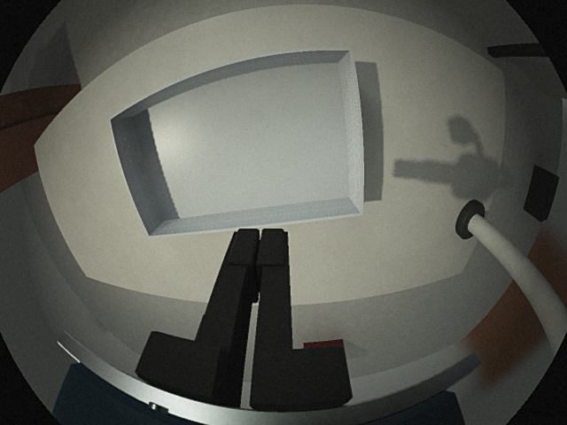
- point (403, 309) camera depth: 1480 millimetres.
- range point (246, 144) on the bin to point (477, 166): 428 millimetres.
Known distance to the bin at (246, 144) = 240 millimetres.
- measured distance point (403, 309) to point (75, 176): 2392 millimetres.
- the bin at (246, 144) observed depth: 240 millimetres.
